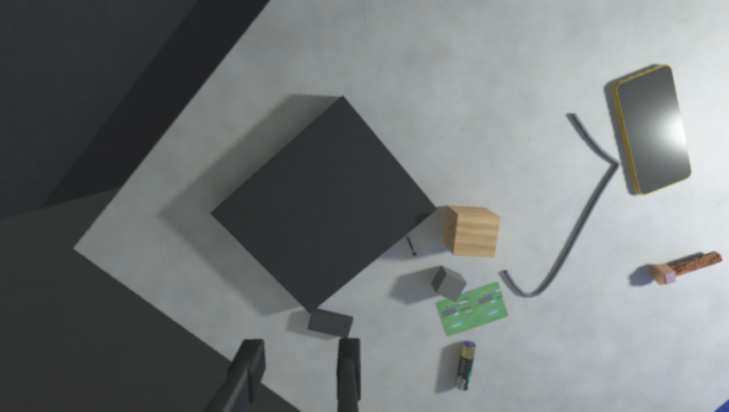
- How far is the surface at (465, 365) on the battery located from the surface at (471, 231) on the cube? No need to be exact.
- 20 cm.
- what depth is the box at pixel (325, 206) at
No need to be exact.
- 44 cm.
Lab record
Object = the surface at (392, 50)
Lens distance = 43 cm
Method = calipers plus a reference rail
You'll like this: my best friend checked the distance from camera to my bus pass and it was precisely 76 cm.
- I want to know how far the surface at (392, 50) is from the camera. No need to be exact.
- 43 cm.
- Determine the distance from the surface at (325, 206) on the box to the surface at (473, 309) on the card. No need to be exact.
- 24 cm.
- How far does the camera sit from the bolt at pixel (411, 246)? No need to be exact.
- 48 cm.
